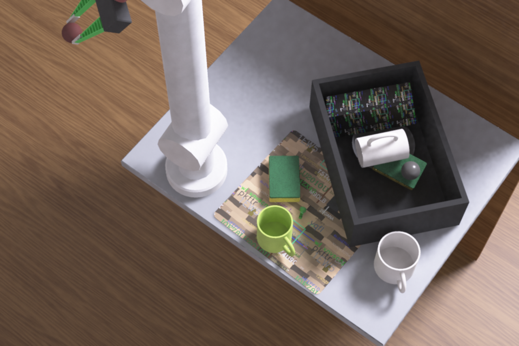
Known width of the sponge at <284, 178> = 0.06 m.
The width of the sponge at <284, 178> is 0.06 m.
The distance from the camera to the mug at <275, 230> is 1.91 m.
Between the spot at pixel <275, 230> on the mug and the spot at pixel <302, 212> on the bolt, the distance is 0.06 m.
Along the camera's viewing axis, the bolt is 1.92 m out.
